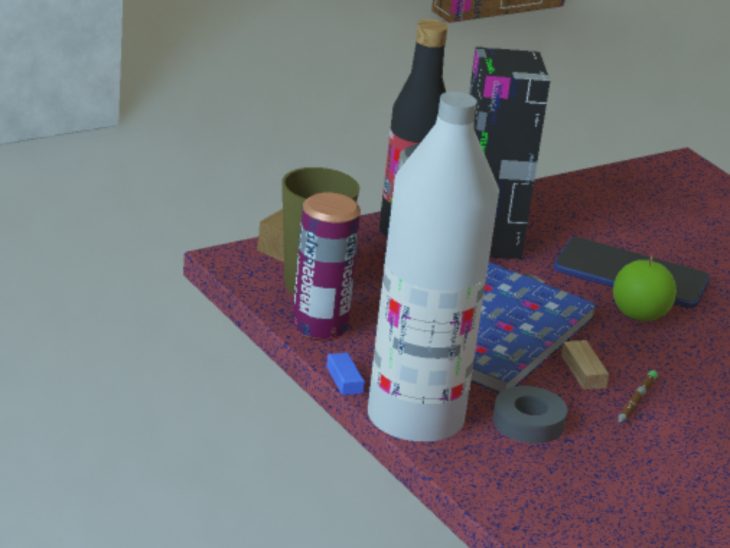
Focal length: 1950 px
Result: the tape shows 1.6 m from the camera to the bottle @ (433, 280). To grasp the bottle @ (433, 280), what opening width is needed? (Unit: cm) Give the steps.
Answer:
Depth = 160.0 cm (your figure)
Edge pixels: (386, 259), (484, 273)
Size in pixels = √((484 - 386)² + (273 - 259)²) = 99 px
Actual size = depth · size in pixels / focal length = 160.0 · 99 / 1950 = 8.1 cm
